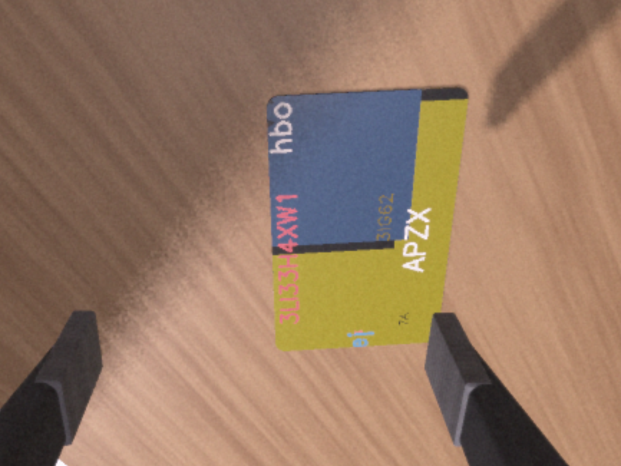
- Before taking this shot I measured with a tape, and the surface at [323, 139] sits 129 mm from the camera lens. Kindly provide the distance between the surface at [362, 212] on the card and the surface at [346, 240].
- 8 mm
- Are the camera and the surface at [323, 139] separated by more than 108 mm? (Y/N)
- Y
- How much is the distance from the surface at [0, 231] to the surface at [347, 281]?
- I get 89 mm.
